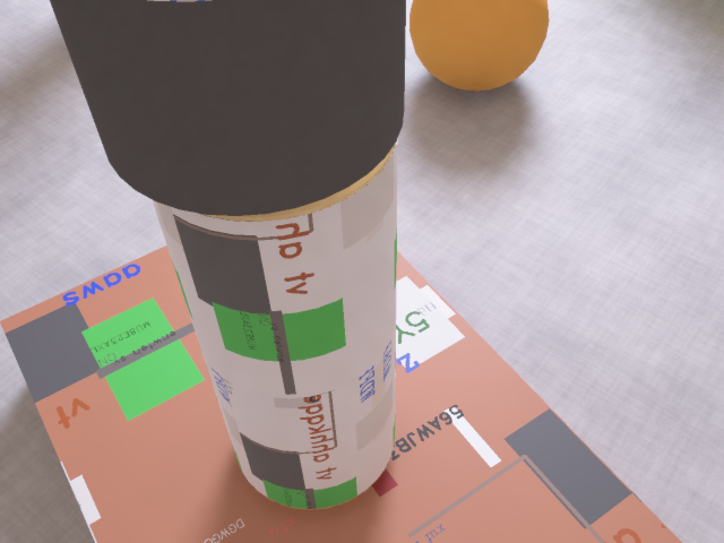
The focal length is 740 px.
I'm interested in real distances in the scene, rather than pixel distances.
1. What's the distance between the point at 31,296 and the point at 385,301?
22.6 centimetres
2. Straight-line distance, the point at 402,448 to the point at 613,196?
19.4 centimetres
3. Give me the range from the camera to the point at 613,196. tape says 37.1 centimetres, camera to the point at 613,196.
37.1 centimetres
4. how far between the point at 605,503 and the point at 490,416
4.5 centimetres
